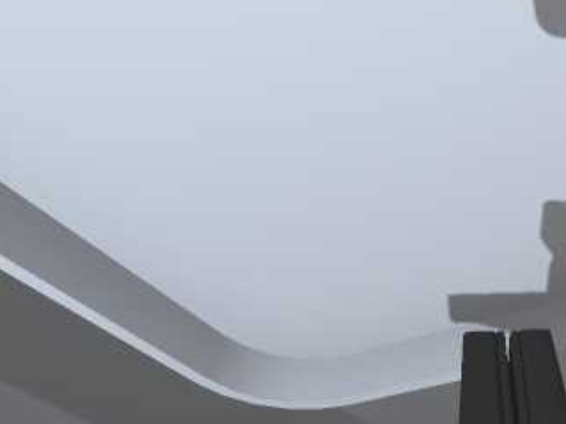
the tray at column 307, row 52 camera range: 17.1 cm
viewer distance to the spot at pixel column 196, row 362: 27.9 cm
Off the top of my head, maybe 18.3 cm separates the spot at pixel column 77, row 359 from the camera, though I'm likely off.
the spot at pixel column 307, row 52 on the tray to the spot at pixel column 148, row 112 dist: 5.7 cm
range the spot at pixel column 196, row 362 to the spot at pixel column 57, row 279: 6.8 cm
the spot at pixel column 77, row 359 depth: 34.2 cm
